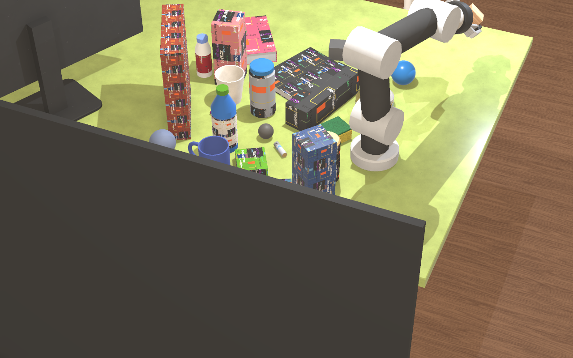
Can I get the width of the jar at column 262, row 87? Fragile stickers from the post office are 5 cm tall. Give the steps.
Depth ≈ 255.3 cm
Edge pixels: (249, 88), (274, 87)
Span in pixels = √((274 - 249)² + (88 - 87)²) = 25 px
Focal length ≈ 1000 px
Real span = depth · span in pixels / focal length = 255.3 · 25 / 1000 = 6.4 cm
